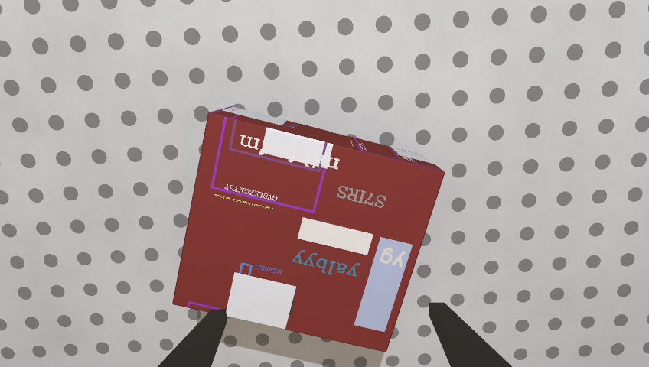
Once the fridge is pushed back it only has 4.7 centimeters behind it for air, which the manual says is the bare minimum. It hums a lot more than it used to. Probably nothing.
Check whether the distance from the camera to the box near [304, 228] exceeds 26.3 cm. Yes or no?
No.
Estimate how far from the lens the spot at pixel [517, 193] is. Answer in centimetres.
25.2 cm, roughly.
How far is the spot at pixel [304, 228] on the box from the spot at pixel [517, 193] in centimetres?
Somewhere around 13.3 cm.
